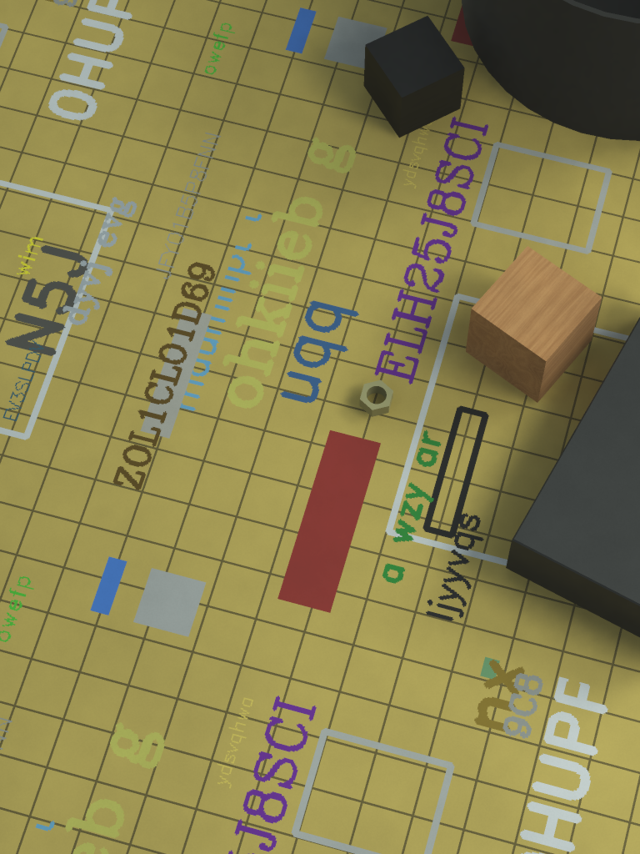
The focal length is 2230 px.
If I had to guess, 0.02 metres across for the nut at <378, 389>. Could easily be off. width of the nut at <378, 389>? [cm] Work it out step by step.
Distance ≈ 118.4 cm
Edges: (362, 394), (390, 402)
Apparent size = √((390 - 362)² + (402 - 394)²) = 29 px
Physical size = distance × apparent size / focal length = 118.4 × 29 / 2230 = 1.5 cm
